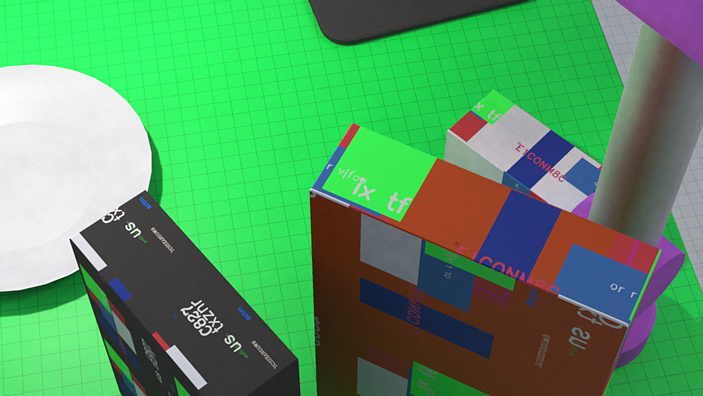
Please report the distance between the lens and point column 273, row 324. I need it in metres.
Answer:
1.039 m.
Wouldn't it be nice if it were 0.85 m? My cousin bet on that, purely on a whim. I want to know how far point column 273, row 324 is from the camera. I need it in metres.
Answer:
1.039 m.
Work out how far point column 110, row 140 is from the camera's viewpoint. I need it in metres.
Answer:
1.125 m.
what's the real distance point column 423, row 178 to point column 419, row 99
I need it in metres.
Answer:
0.418 m.
